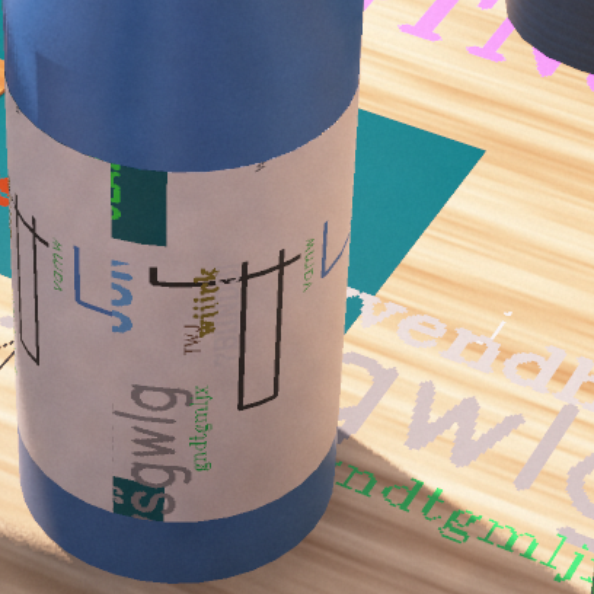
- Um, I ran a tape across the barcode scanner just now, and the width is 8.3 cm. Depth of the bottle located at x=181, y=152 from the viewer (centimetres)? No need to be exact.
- Somewhere near 42 cm.
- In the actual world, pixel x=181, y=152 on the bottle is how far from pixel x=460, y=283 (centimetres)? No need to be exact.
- About 14 cm apart.
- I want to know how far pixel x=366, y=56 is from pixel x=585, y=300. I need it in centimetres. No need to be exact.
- I'd say 9 cm.
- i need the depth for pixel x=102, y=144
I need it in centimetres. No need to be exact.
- It's roughly 42 cm from the lens.
